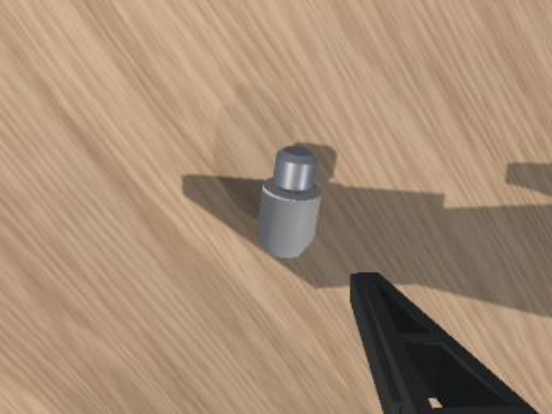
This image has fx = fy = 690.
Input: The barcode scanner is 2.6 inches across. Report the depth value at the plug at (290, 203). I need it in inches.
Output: ~9.3 inches
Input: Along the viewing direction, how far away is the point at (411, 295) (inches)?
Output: ~11.1 inches
